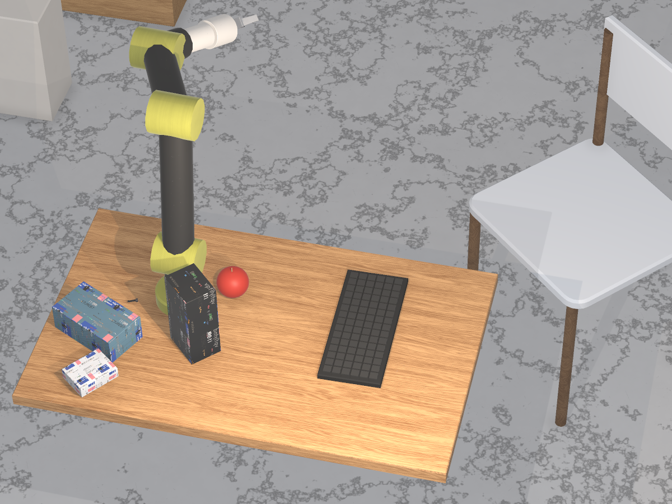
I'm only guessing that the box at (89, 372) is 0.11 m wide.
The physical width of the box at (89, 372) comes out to 0.09 m.
